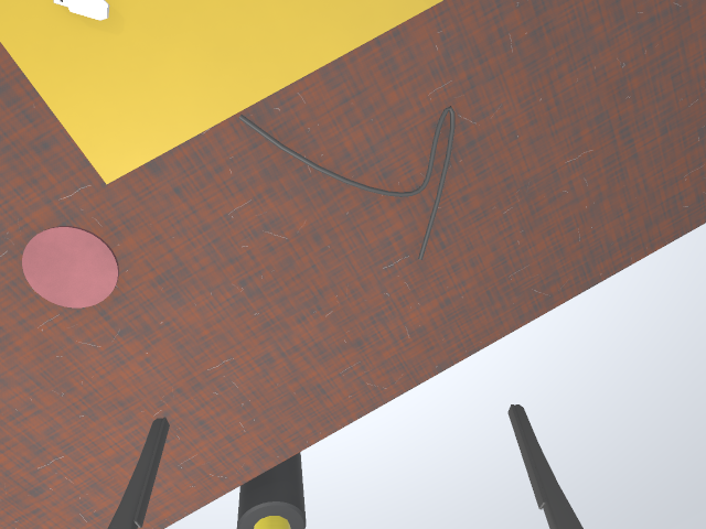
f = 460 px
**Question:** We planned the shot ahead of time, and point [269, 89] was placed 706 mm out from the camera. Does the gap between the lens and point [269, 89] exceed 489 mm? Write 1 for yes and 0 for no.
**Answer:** 1

